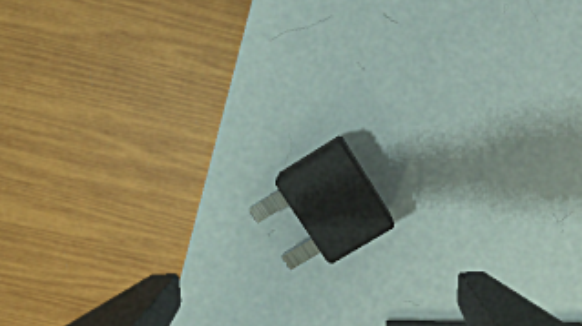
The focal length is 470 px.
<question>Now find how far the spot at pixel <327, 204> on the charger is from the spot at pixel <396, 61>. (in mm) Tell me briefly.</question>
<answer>~58 millimeters</answer>
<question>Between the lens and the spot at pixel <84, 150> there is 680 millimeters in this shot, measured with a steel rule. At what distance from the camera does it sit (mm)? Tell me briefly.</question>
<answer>Depth: 680 millimeters.</answer>
